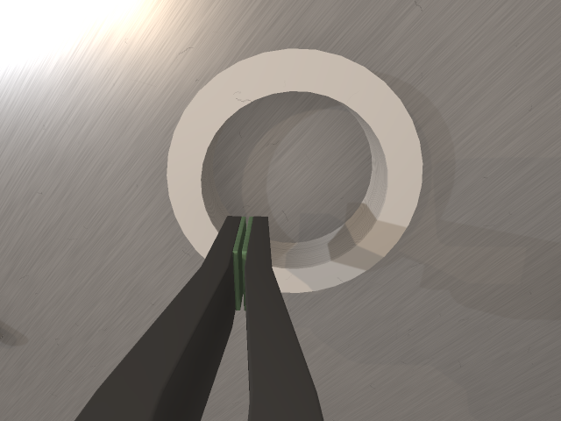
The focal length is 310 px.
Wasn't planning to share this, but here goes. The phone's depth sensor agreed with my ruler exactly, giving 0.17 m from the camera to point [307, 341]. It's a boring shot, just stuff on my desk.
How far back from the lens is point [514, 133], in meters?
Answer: The depth is 0.125 m.
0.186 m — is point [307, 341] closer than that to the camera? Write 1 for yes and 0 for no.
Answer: 1
